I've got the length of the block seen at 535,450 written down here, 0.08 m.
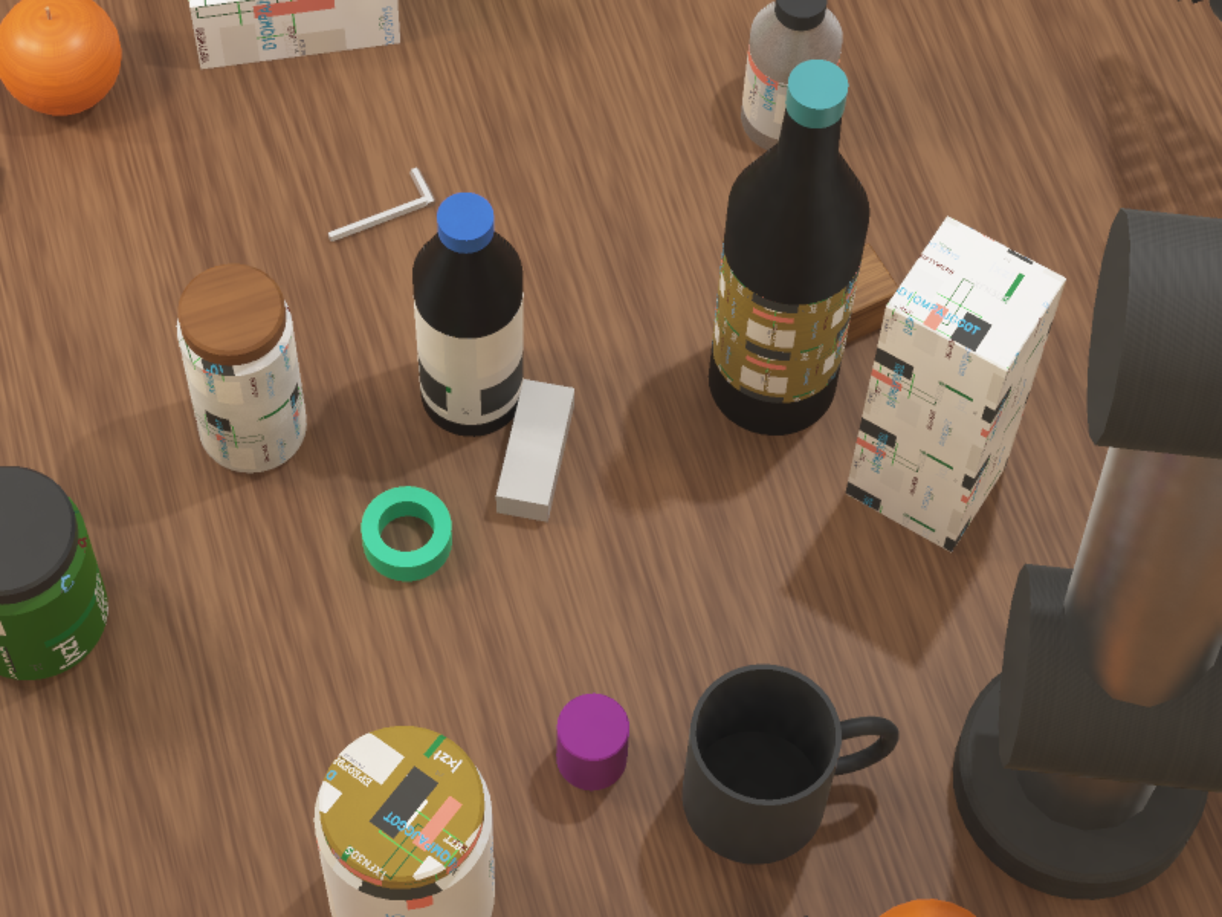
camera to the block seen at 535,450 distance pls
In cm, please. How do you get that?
Actual size ~ 8.0 cm, as given
Edges: (520, 516), (550, 383)
Apparent size = sqrt((550 - 520)**2 + (516 - 383)**2) = 136 px
Focal length ~ 2830 px
Depth = focal length * actual size / apparent size = 2830 * 8.0 / 136 = 166.5 cm
